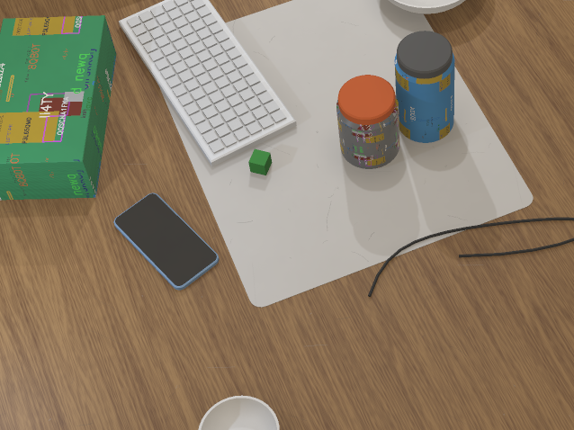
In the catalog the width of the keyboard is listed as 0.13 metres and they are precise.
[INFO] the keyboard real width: 0.13 metres
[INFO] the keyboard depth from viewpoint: 1.87 metres
